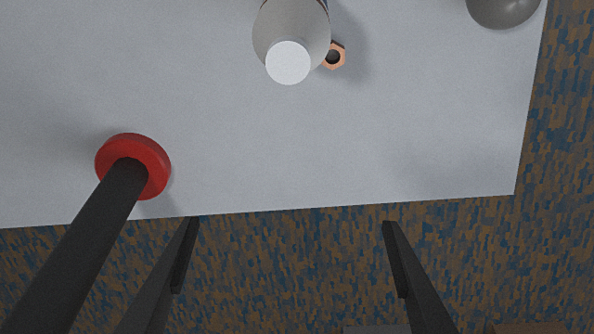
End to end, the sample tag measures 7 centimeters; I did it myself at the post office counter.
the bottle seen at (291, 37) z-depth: 30 centimeters
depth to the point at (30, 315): 33 centimeters
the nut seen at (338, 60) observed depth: 49 centimeters
